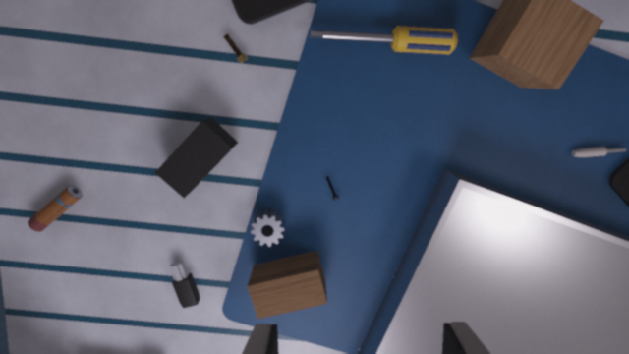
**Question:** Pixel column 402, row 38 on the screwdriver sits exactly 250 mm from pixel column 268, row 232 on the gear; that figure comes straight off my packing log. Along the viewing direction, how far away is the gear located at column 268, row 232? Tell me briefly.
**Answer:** 438 mm from the camera.

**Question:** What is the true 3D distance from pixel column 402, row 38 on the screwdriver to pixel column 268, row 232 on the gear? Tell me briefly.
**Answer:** 250 mm, as you mentioned.

